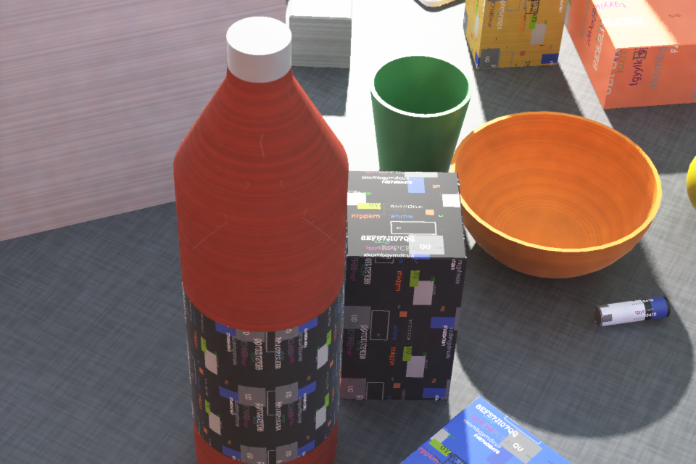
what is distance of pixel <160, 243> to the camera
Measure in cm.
95.6 cm
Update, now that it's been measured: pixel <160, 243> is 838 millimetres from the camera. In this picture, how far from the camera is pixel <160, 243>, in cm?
83.8 cm
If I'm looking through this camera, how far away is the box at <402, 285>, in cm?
68.8 cm
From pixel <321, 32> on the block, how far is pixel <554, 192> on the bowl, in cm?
20.9 cm
